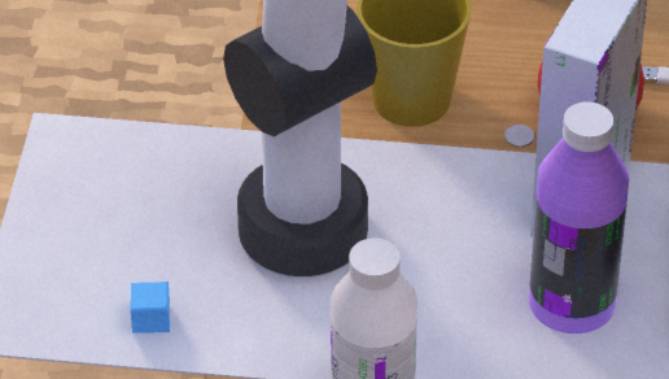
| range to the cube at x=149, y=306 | 168 cm |
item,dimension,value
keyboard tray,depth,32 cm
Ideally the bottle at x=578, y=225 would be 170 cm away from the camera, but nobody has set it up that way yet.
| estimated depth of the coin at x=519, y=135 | 182 cm |
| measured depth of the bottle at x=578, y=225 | 162 cm |
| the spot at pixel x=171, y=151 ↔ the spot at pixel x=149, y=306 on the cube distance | 17 cm |
